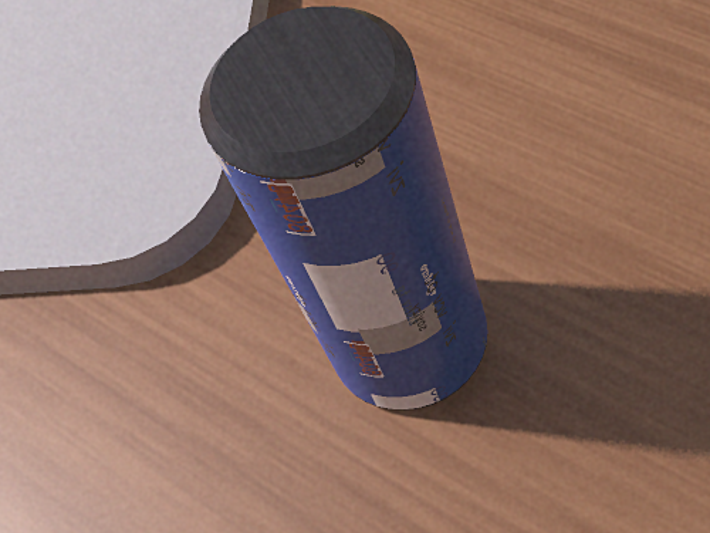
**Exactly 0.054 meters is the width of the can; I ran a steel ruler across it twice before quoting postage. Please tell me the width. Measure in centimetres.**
5.4 centimeters

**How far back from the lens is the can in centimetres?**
Approximately 27.8 centimeters

